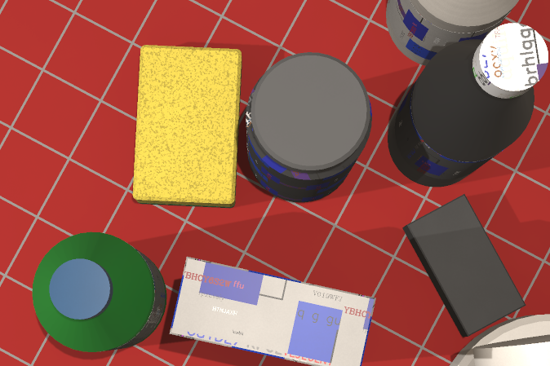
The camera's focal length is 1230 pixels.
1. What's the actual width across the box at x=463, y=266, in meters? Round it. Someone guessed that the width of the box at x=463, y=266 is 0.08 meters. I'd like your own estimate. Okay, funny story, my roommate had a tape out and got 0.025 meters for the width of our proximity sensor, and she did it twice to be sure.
Maybe 0.04 meters.
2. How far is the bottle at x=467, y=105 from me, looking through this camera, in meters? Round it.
Close to 0.59 meters.
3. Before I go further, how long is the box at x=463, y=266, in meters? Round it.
It's about 0.08 meters long.
